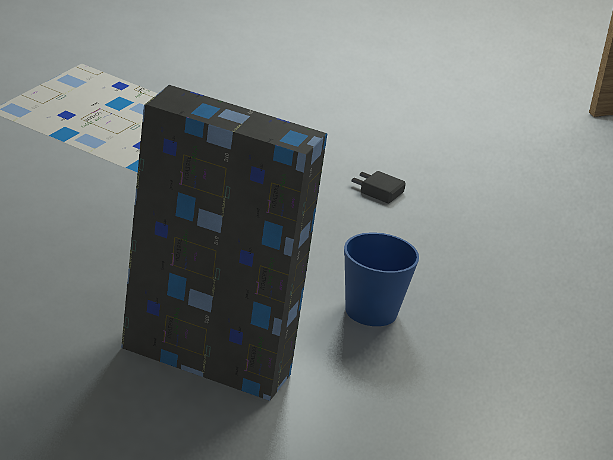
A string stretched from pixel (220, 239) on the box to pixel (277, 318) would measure 0.1 m.
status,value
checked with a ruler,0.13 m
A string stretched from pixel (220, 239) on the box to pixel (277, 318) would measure 0.13 m.
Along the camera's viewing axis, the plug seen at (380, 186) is 2.94 m out.
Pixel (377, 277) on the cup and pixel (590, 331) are 0.36 m apart.
